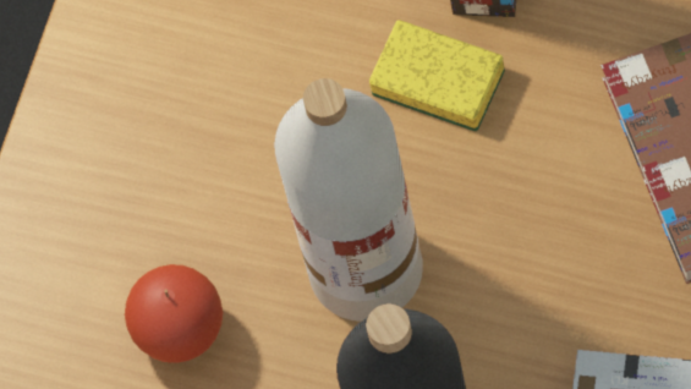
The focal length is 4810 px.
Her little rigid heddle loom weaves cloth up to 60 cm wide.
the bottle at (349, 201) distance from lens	347 cm
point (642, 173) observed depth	370 cm
